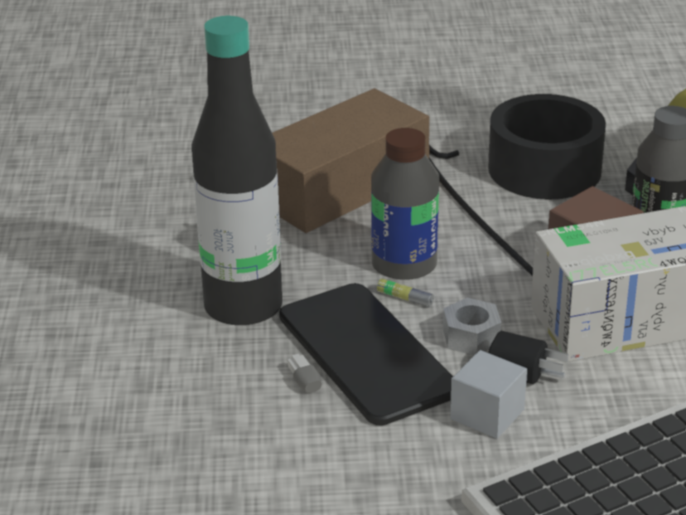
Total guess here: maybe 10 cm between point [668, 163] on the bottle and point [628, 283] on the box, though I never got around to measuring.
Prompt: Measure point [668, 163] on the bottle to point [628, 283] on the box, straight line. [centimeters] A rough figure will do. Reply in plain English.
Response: Somewhere around 14 cm.

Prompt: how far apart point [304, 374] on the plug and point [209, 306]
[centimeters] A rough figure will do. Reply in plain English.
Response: I get 11 cm.

